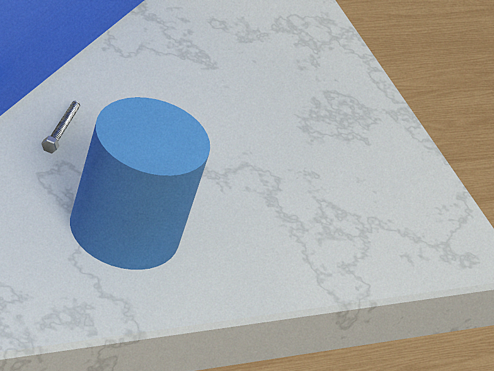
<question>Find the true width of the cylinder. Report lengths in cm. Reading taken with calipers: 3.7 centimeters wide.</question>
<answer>3.7</answer>
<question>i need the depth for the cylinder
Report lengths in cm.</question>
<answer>56.9</answer>
